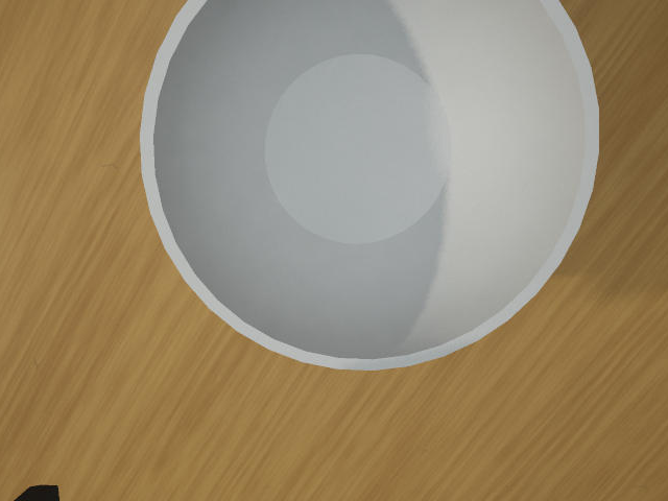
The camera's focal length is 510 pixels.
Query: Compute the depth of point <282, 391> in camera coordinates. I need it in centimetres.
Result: 16.9 cm
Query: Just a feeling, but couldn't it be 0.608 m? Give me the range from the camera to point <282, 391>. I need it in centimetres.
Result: 16.9 cm
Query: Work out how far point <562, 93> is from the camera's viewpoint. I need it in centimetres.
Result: 11.6 cm
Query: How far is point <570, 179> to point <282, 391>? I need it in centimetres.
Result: 10.7 cm
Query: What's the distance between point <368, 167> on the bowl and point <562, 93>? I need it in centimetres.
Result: 5.2 cm
